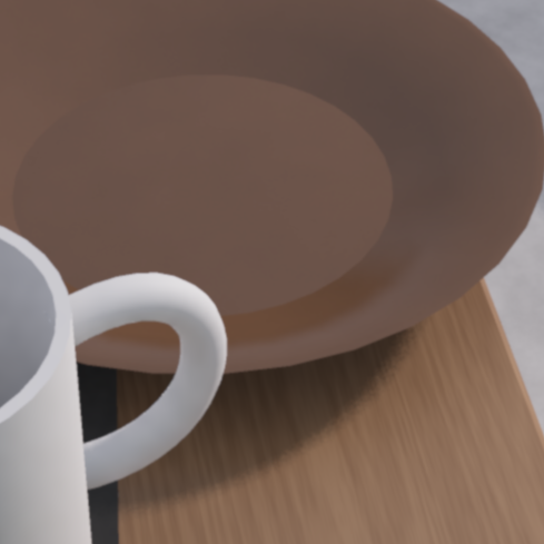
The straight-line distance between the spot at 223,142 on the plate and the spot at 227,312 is 6.8 cm.
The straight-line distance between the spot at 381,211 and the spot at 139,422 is 11.5 cm.
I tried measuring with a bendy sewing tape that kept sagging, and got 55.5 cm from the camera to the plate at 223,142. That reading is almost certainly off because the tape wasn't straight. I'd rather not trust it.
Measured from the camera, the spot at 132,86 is 57.6 cm away.
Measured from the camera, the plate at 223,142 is 55.7 cm away.
